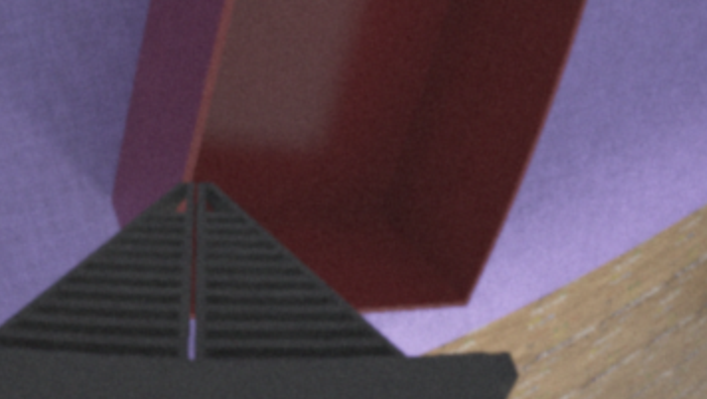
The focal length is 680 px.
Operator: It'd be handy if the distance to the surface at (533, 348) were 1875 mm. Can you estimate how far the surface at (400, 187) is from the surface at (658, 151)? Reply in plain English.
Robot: Straight-line distance, the surface at (658, 151) to the surface at (400, 187): 257 mm.
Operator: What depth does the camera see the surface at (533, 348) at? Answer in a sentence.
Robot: The range from the camera to the surface at (533, 348) is 2236 mm.
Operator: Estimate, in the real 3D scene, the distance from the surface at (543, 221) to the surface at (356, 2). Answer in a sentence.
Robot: The surface at (543, 221) and the surface at (356, 2) are 231 mm apart.
